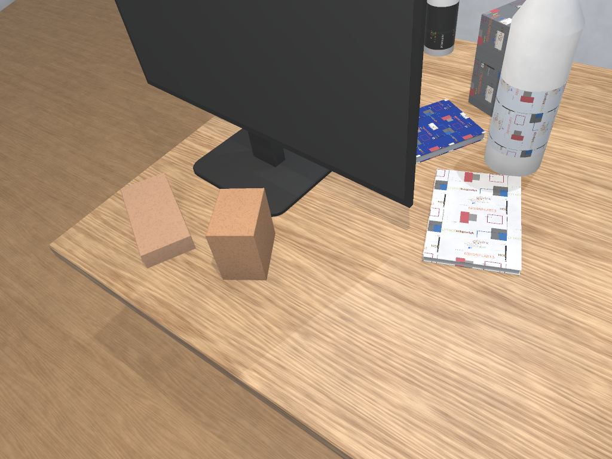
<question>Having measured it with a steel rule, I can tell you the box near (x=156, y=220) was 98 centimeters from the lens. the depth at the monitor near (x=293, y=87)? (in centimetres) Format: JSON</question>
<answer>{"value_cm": 84.9}</answer>
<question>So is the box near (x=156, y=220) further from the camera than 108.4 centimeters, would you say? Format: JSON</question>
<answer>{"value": false}</answer>
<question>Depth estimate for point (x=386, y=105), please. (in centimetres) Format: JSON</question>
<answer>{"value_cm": 72.5}</answer>
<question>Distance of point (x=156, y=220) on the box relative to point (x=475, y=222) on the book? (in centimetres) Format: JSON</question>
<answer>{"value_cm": 62.9}</answer>
